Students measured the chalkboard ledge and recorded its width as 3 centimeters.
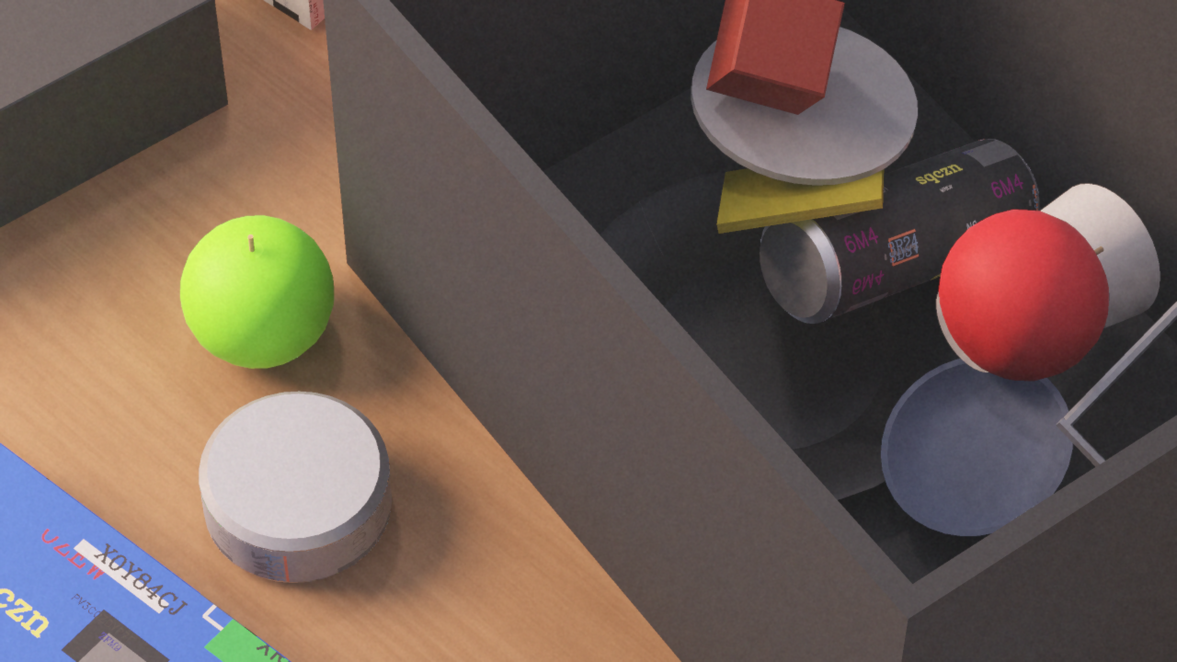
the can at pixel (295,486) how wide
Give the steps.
Depth ≈ 155.0 cm
Endpoints: (201, 494), (390, 479)
Apparent size = sqrt((390 - 201)^2 + (494 - 479)^2) = 190 px
Focal length ≈ 3490 px
Actual size = depth * apparent size / focal length = 155.0 * 190 / 3490 = 8.4 cm
